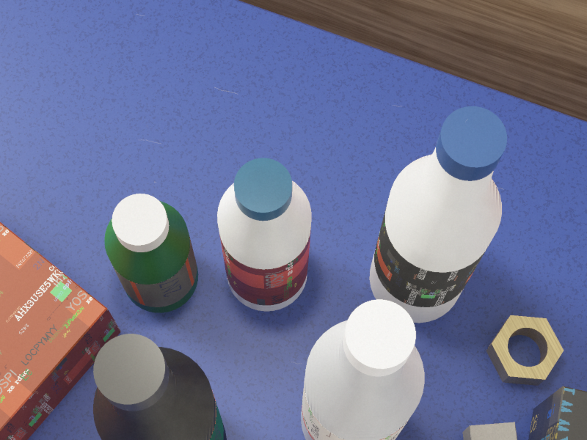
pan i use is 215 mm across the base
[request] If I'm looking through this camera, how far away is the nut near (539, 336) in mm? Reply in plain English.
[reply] The z-distance from the camera to the nut near (539, 336) is 695 mm.
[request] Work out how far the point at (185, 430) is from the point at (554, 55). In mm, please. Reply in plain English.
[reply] The segment joining the point at (185, 430) and the point at (554, 55) has a length of 477 mm.
